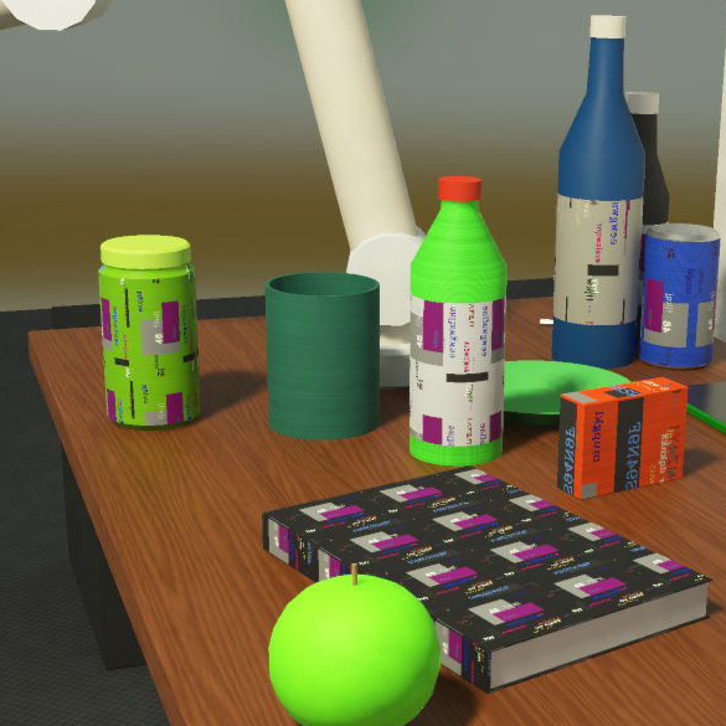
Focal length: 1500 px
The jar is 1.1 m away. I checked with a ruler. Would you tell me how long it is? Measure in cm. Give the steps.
Distance ≈ 110.0 cm (from the question)
Endpoints: (144, 236), (154, 429)
Apparent span = √((154 - 144)² + (429 - 236)²) = 193 px
Real span = distance · apparent span / focal length = 110.0 · 193 / 1500 = 14.2 cm
